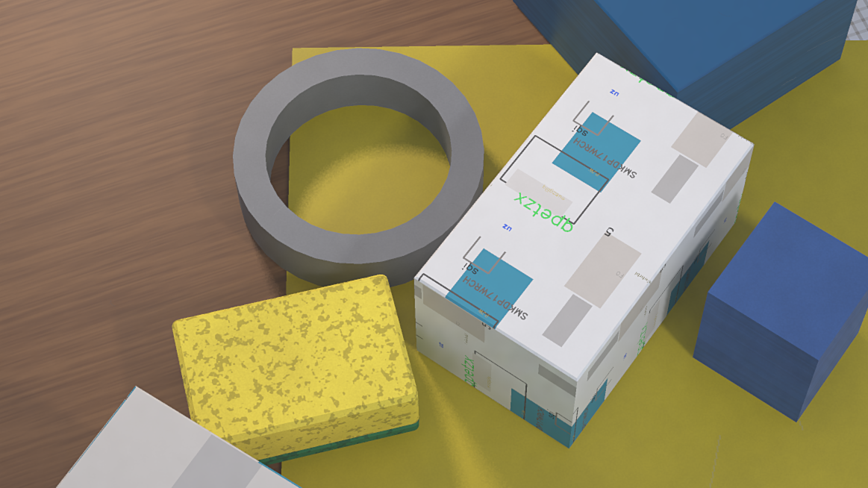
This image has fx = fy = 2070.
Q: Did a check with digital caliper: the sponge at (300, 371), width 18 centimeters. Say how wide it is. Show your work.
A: True size ≈ 18.0 cm (given)
So the width is 18.0 cm.
